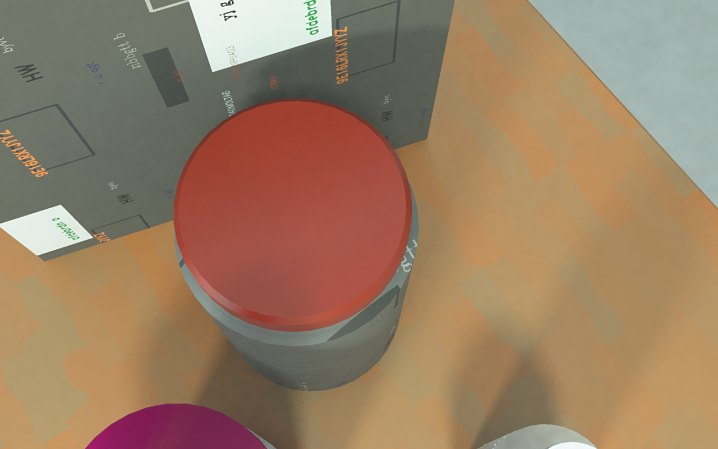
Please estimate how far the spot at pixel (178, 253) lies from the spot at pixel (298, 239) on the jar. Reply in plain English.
The direct distance between the spot at pixel (298, 239) on the jar and the spot at pixel (178, 253) works out to 4 cm.
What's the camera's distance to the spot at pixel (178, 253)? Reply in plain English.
The camera is separated from the spot at pixel (178, 253) by 29 cm.
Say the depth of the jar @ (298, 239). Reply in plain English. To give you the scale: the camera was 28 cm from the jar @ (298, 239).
Relative to the camera, the jar @ (298, 239) sits at a depth of 28 cm.
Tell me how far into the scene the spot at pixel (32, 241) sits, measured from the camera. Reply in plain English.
The depth of the spot at pixel (32, 241) is 40 cm.
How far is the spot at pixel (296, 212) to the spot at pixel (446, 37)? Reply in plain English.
Measured in 3D, the distance from the spot at pixel (296, 212) to the spot at pixel (446, 37) is 11 cm.
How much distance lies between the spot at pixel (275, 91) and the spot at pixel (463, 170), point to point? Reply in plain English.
In the real scene, the spot at pixel (275, 91) and the spot at pixel (463, 170) are separated by 13 cm, point to point.
